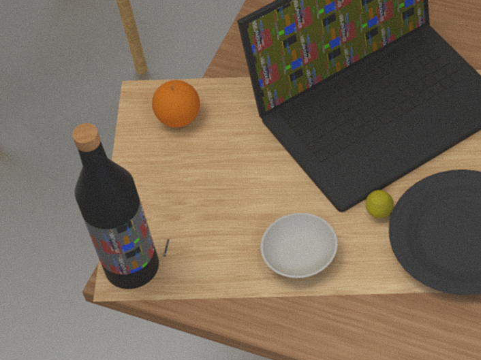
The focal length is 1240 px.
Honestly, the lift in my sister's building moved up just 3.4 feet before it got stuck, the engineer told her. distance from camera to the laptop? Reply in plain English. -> The laptop sits about 6.2 feet away.
